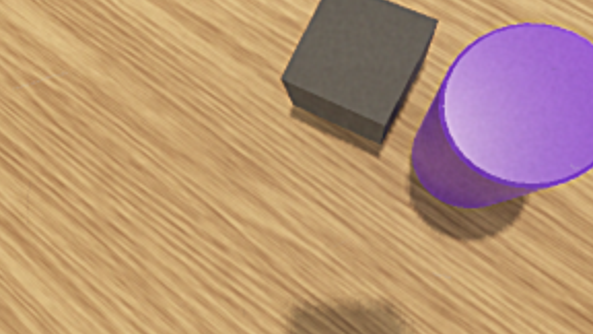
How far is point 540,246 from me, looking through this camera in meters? 0.209
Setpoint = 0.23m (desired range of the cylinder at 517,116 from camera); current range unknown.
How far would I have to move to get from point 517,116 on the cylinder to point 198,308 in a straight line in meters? 0.134
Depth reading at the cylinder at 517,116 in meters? 0.139
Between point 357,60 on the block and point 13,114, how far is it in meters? 0.149
